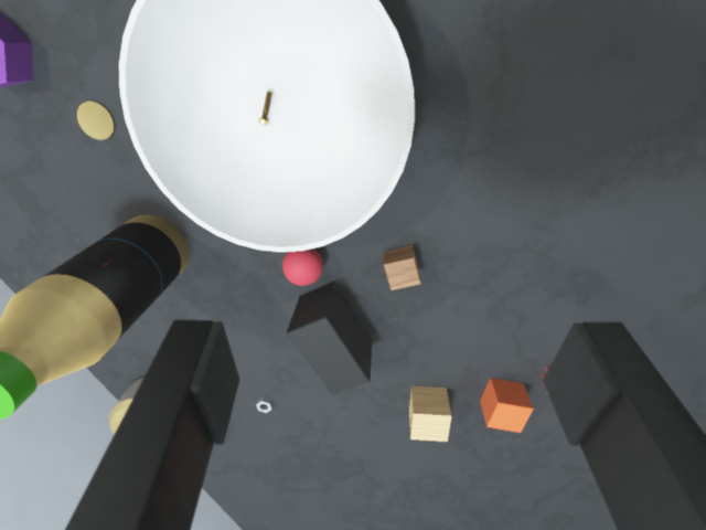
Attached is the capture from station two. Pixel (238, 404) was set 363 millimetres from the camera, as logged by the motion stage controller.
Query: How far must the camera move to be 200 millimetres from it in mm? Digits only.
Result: 163
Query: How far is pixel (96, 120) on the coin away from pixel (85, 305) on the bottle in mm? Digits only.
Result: 126
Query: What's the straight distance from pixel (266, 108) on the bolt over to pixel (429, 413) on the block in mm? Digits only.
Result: 248
